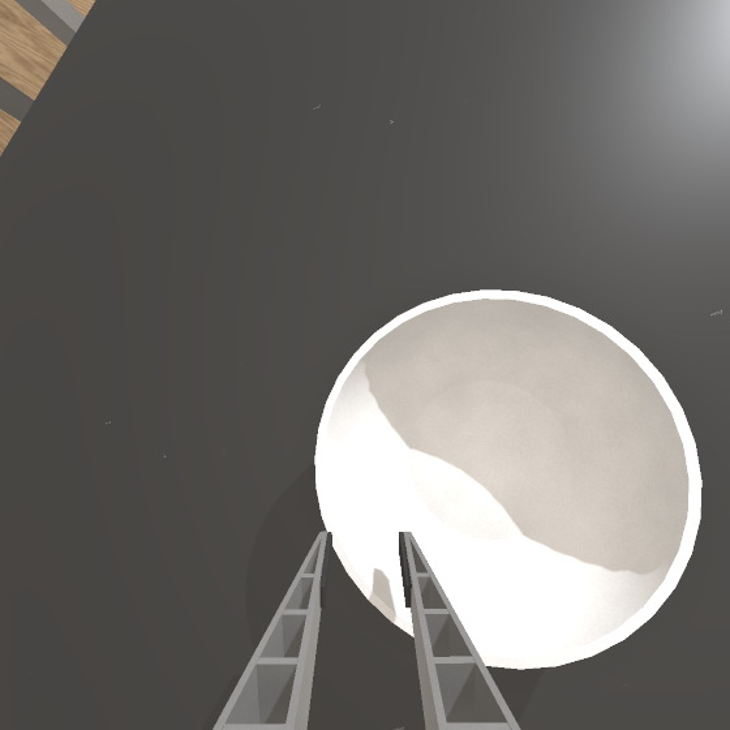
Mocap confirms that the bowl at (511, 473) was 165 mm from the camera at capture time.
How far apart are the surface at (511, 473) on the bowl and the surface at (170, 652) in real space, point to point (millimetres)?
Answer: 182 mm
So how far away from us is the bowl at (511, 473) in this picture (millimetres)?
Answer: 165 mm
